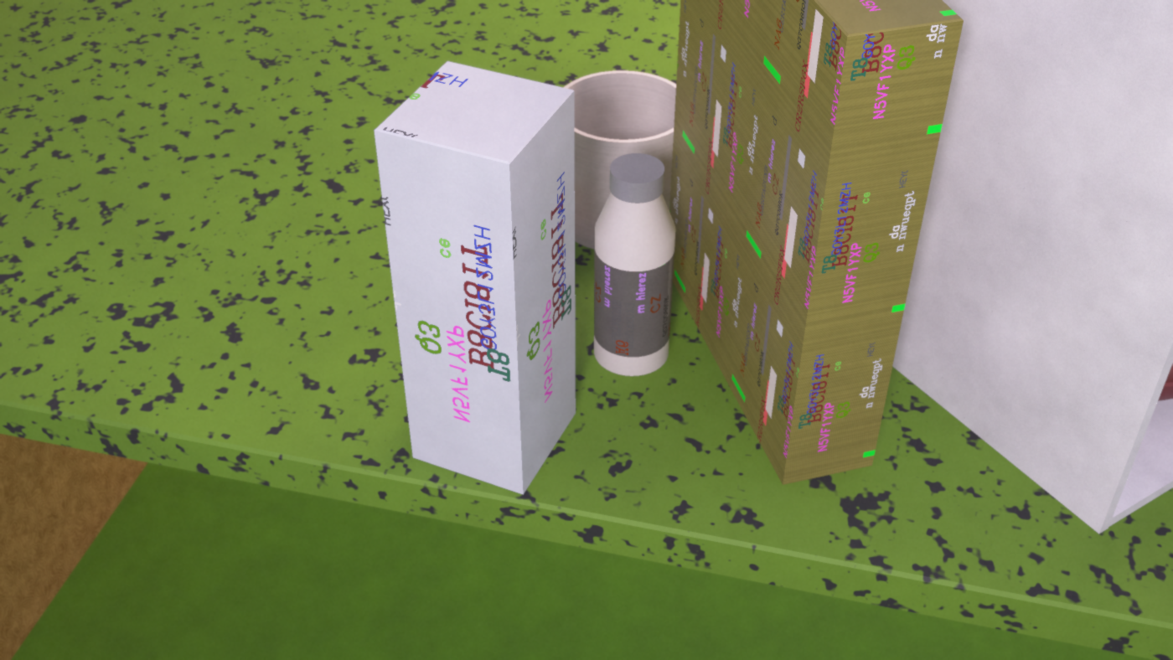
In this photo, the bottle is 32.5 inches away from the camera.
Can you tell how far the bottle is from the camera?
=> 32.5 inches
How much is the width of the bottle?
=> 2 inches
